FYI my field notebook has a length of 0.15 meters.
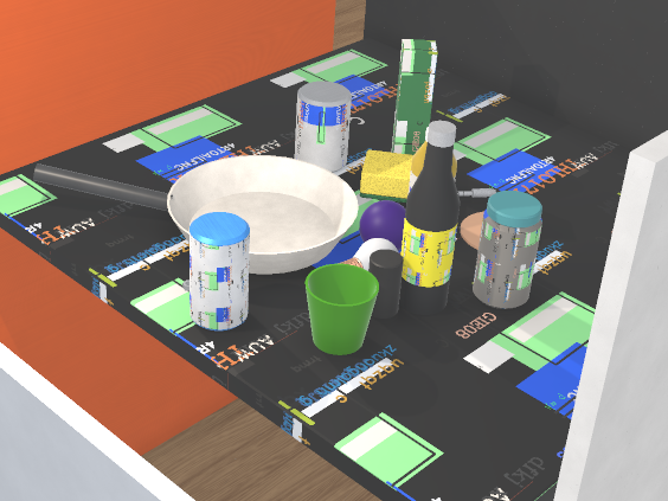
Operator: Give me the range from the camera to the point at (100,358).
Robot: Its depth is about 2.06 meters.
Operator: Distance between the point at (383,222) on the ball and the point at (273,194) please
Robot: approx 0.2 meters
